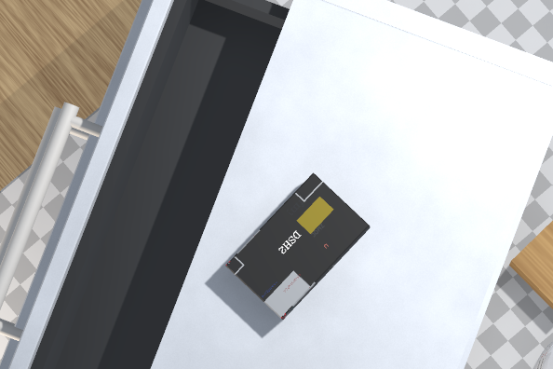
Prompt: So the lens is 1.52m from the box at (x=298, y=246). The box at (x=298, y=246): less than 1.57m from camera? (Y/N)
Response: Y

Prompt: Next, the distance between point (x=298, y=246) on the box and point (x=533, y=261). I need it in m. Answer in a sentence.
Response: It comes to 0.4m.

